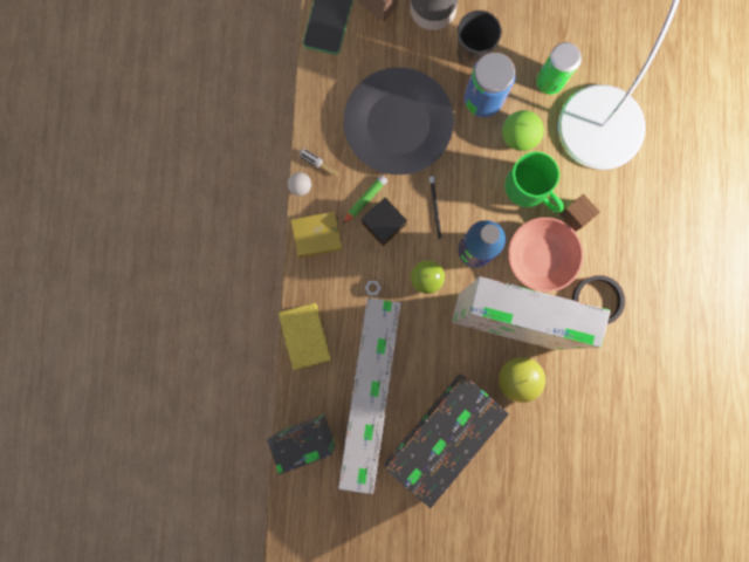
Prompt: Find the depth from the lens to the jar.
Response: approximately 1.39 metres

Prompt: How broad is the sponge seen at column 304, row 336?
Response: approximately 0.07 metres

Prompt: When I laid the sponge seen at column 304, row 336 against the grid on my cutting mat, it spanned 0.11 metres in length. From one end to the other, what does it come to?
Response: 0.11 metres

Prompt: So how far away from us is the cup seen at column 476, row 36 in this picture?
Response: approximately 1.64 metres

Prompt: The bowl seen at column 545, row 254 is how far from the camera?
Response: approximately 1.61 metres

